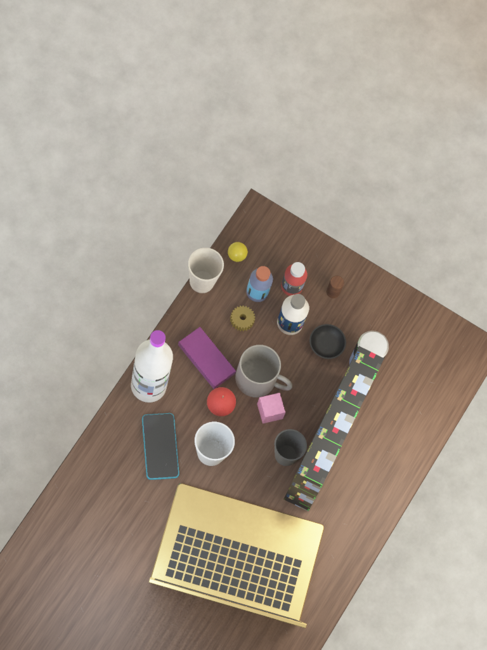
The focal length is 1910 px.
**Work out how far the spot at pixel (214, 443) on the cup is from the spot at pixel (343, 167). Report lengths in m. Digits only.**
1.2

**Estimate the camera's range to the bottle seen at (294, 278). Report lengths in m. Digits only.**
4.08

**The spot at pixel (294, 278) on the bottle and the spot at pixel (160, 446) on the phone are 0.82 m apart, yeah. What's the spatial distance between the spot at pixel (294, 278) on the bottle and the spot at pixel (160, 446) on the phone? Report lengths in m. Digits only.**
0.82

